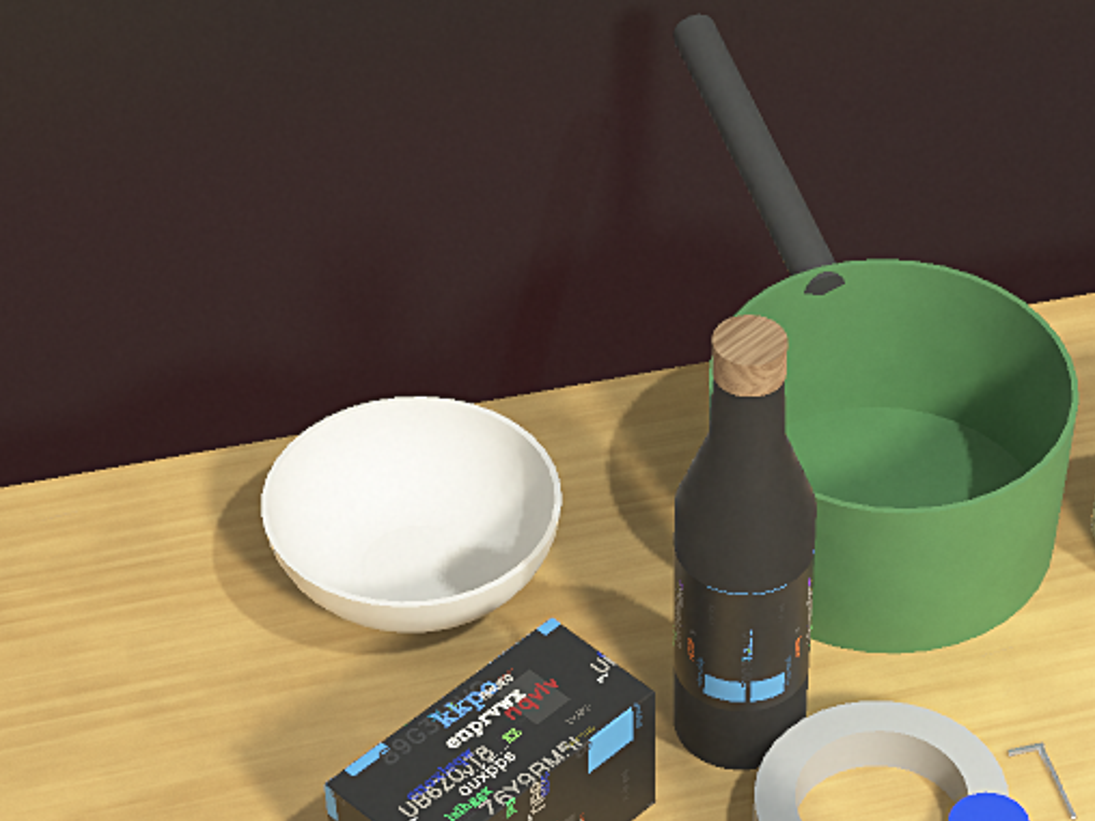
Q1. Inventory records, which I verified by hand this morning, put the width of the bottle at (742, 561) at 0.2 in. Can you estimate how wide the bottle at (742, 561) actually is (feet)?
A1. 0.2 in can't be right. It looks like about 0.2 feet.

